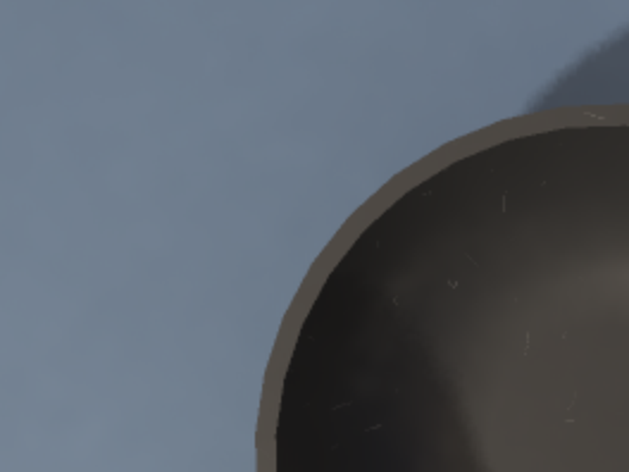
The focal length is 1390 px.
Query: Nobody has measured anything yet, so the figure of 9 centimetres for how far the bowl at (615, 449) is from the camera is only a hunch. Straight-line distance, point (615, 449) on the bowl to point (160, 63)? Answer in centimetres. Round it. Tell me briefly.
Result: ~10 centimetres
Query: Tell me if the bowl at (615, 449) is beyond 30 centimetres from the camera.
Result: No
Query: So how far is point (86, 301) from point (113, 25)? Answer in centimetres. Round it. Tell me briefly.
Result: Roughly 5 centimetres in a straight line.
